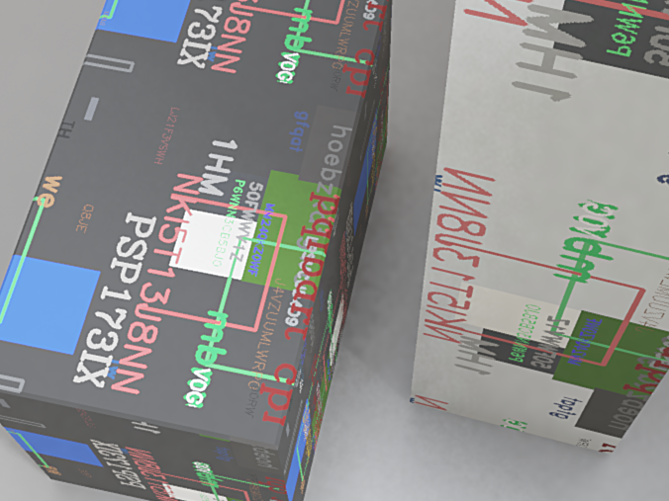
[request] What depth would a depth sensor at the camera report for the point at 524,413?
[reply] 30.6 centimeters
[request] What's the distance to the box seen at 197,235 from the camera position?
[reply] 26 centimeters
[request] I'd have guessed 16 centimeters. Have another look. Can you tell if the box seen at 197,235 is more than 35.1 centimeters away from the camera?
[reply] no
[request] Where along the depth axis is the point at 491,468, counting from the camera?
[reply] 31.6 centimeters
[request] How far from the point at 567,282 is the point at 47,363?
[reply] 10.5 centimeters
